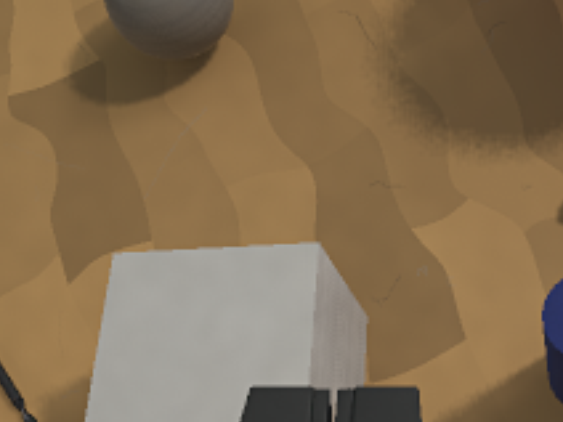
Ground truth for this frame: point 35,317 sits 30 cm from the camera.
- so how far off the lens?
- 30 cm.
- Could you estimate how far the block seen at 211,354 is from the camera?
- ~21.2 cm.
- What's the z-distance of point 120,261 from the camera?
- ~23.2 cm.
